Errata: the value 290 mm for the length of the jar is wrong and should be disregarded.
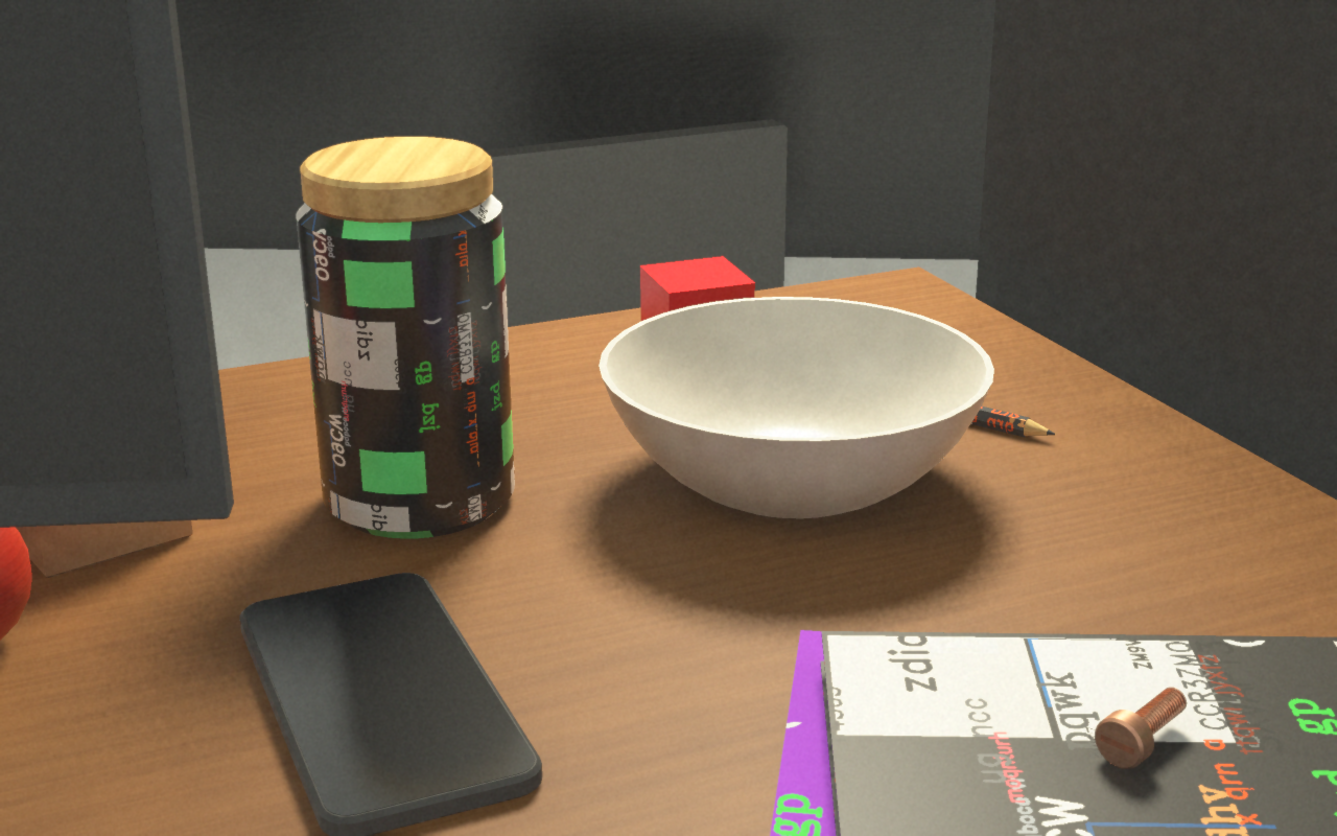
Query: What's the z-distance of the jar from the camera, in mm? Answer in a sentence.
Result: It's 638 mm away.
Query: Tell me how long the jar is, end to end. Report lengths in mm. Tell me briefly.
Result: Estimated 155 mm.
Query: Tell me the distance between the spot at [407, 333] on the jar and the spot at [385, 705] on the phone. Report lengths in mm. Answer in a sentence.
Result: It comes to 150 mm.
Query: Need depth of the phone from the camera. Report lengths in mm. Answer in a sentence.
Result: It's 552 mm away.
